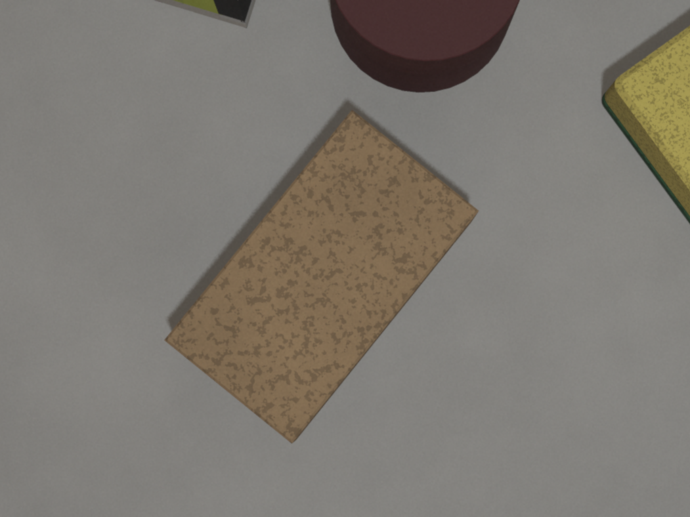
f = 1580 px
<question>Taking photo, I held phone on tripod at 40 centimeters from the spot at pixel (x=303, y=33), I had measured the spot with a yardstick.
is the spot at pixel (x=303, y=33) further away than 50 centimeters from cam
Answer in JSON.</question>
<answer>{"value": false}</answer>
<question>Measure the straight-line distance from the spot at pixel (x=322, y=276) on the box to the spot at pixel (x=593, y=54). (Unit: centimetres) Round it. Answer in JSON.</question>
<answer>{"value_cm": 9}</answer>
